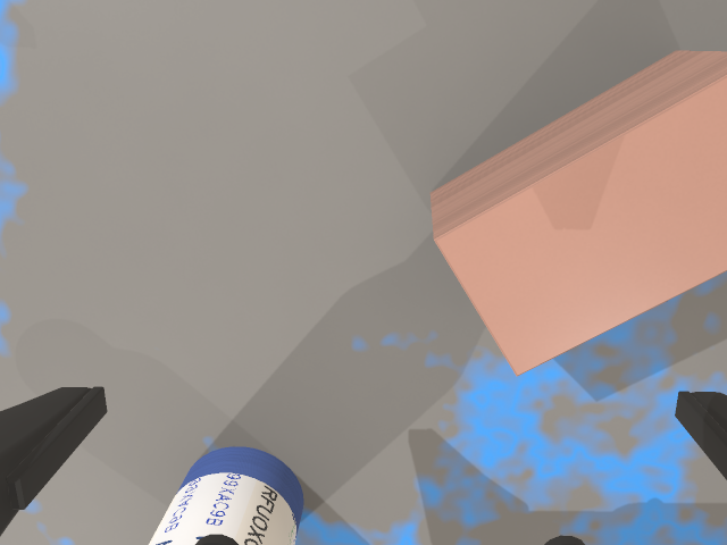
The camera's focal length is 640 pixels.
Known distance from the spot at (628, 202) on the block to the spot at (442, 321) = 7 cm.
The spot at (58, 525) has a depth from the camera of 21 cm.
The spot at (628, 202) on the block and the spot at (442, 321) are 7 cm apart.
